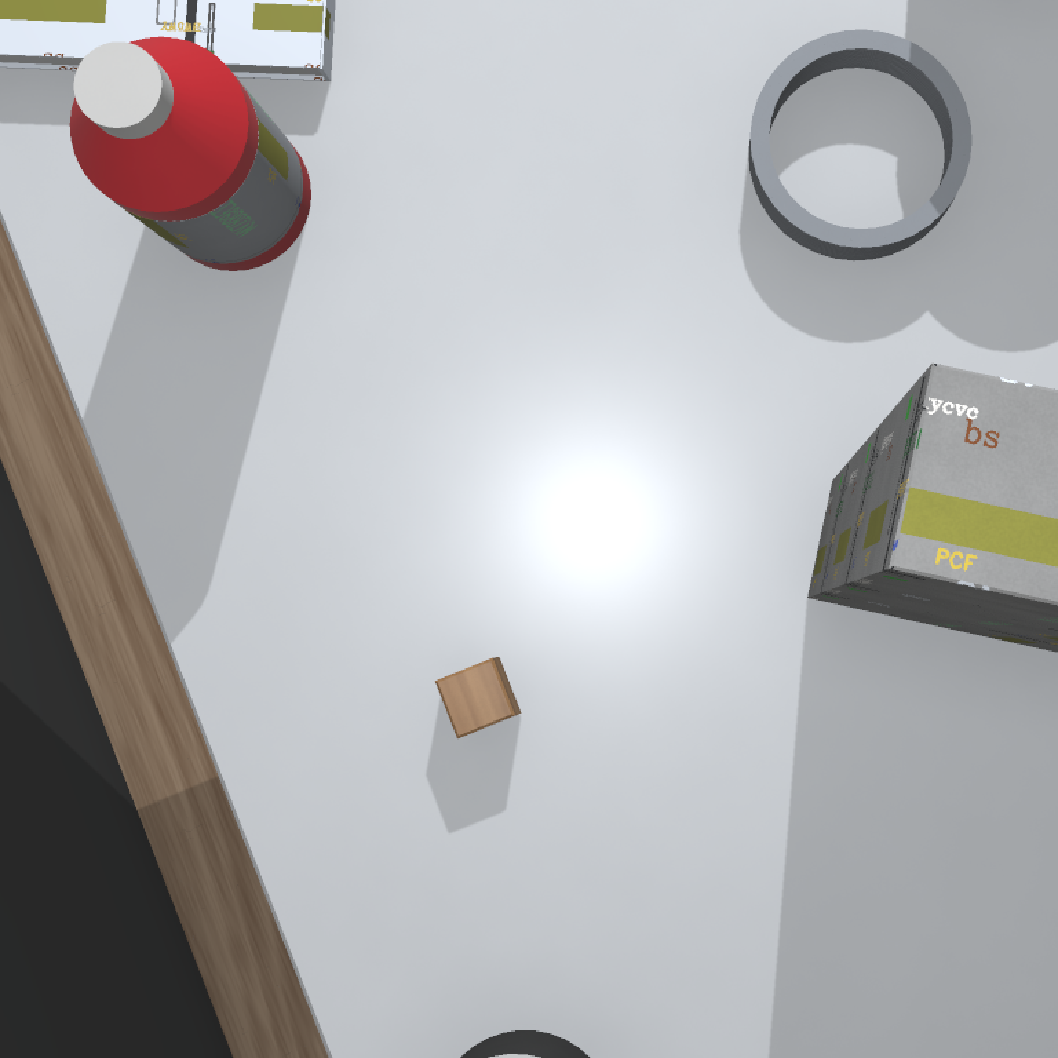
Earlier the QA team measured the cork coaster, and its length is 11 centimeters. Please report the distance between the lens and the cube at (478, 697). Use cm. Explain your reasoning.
Physical size ~ 2.7 cm
Edge pixels: (447, 709), (508, 684)
Size in pixels = sqrt((508 - 447)**2 + (709 - 684)**2) = 66 px
Focal length ~ 1680 px
Distance from the camera = focal length * physical size / size in pixels = 1680 * 2.7 / 66 = 68.7 cm
